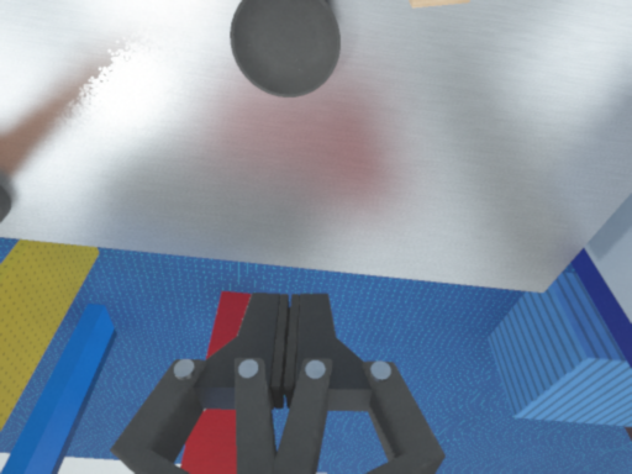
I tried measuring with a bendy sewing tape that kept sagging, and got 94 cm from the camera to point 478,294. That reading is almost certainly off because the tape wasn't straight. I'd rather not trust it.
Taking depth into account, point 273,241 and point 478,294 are 171.3 cm apart.
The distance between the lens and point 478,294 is 196.2 cm.
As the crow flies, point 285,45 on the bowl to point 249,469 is 32.6 cm.
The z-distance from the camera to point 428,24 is 32.1 cm.
